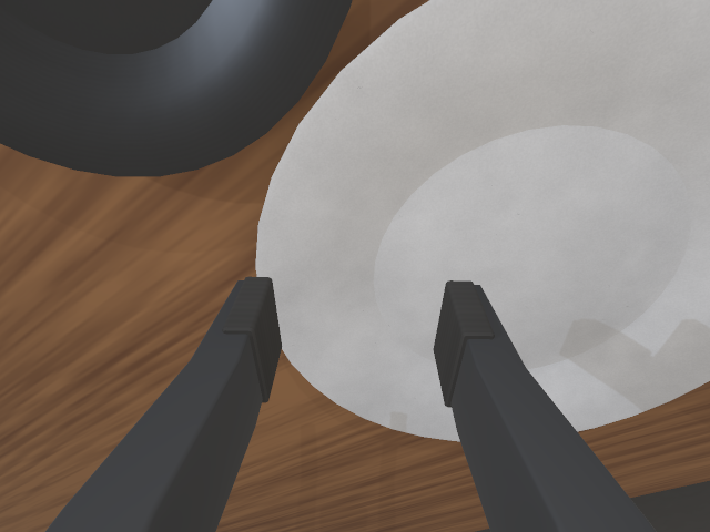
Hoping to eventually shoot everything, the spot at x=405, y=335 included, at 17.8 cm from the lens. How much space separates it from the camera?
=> Approx. 20 cm
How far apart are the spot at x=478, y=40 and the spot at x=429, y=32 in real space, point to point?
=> Approx. 1.6 cm
